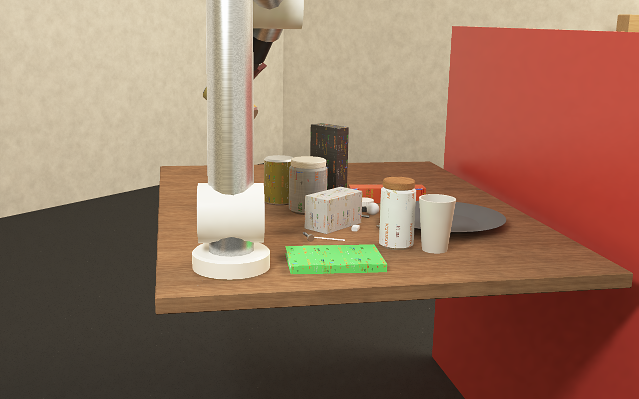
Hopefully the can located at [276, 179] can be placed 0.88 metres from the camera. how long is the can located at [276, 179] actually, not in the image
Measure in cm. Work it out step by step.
Distance ≈ 176.2 cm
Edges: (278, 155), (278, 205)
Apparent size = 205 − 155 = 50 px
Focal length ≈ 740 px
Actual size = distance × apparent size ÷ focal length = 176.2 × 50 ÷ 740 = 11.9 cm
